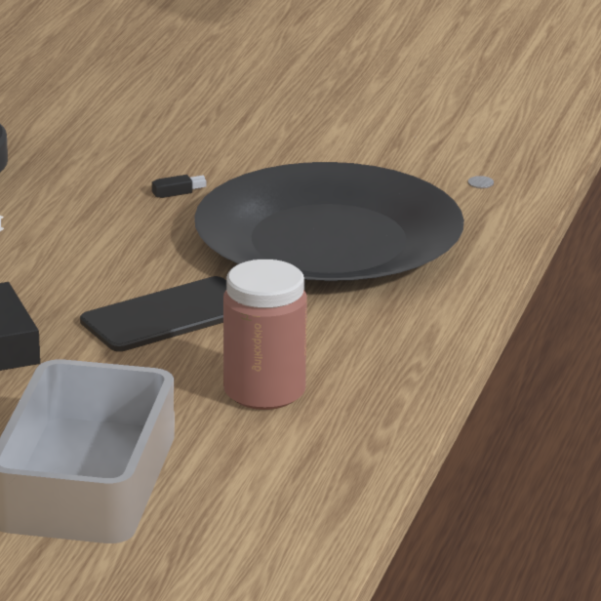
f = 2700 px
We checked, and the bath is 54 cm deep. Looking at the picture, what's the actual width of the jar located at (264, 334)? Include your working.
Depth ≈ 225.5 cm
Opposite edges: (223, 334), (305, 334)
Span in pixels = 305 - 223 = 82 px
Real span = depth * span in pixels / focal length = 225.5 * 82 / 2700 = 6.8 cm
